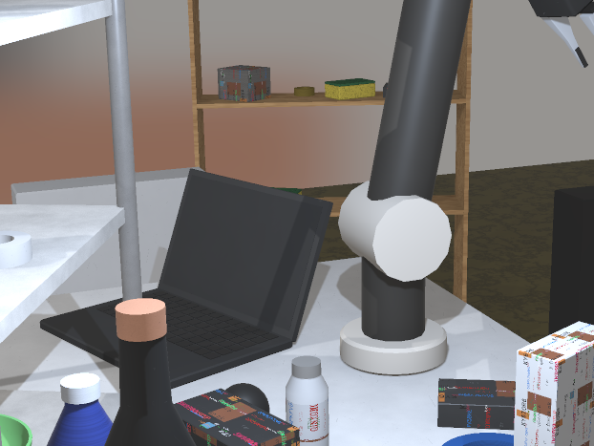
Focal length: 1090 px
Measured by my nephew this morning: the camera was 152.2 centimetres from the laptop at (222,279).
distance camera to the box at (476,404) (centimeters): 116.4
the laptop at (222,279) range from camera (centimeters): 152.2
